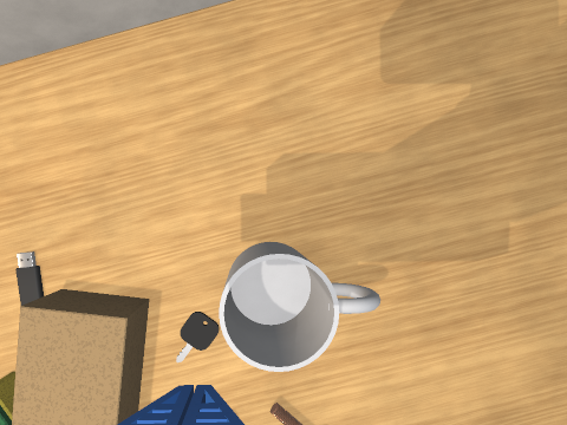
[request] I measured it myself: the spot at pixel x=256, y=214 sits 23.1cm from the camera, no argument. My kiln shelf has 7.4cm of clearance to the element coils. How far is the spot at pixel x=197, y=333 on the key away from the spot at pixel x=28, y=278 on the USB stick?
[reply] 11.6cm.
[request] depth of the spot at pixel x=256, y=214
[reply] 23.1cm.
